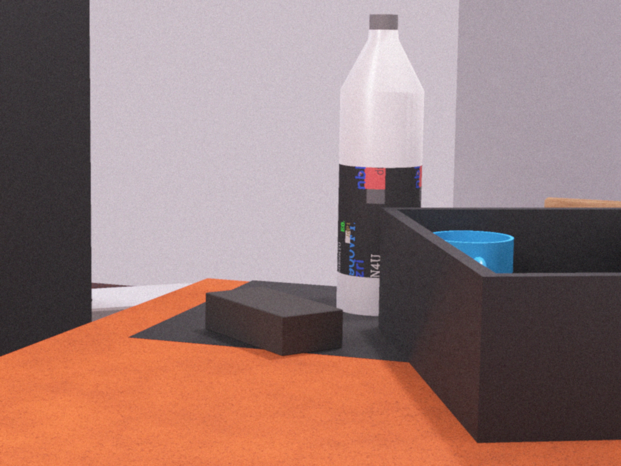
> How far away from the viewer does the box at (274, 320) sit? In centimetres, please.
121.6 centimeters.
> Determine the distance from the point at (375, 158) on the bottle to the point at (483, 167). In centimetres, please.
488.2 centimeters.
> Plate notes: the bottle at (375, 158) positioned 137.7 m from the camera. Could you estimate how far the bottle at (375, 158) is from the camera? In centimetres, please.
That 137.7 m doesn't fit this picture. I'd estimate 137.7 centimeters.
